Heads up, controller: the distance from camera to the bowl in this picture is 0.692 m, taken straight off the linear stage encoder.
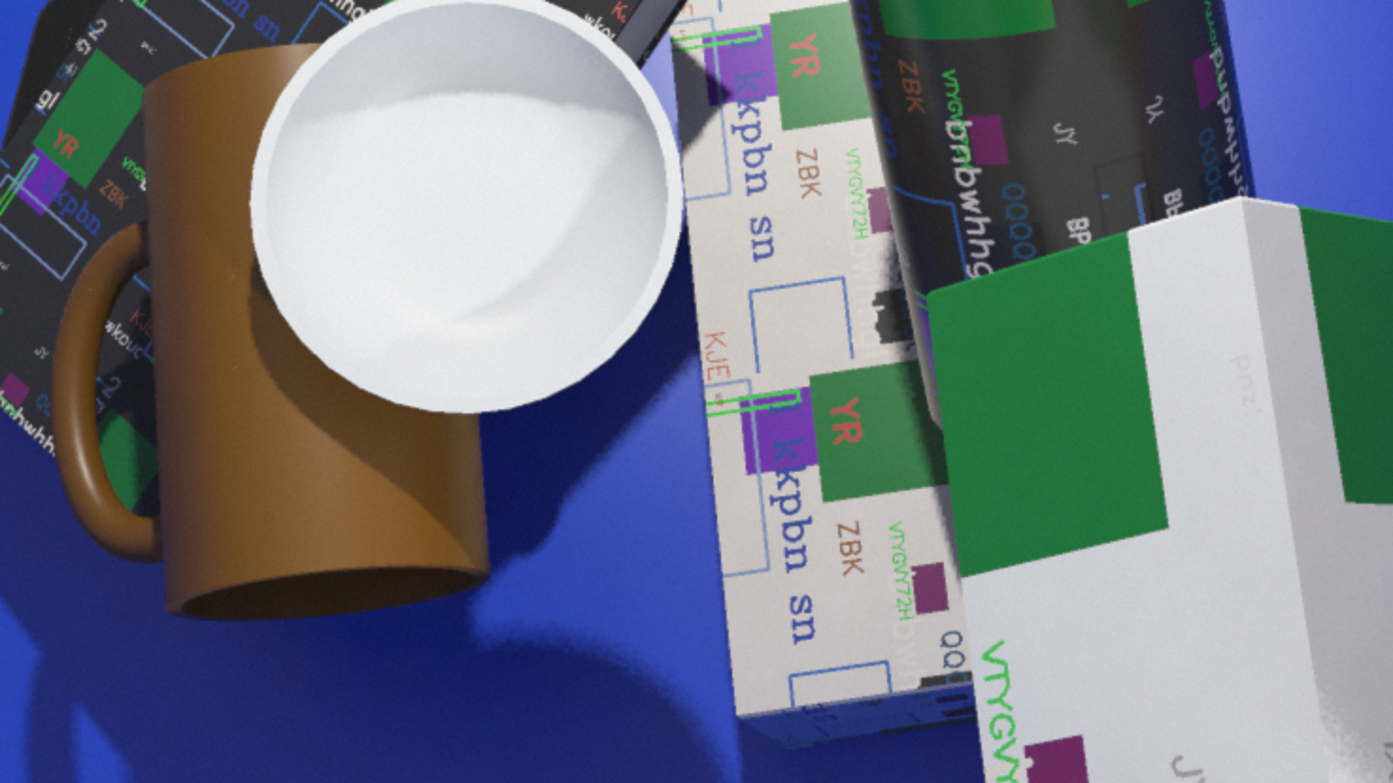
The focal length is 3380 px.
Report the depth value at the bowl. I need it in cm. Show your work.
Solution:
Depth = 69.2 cm, as given
So the depth is 69.2 cm.
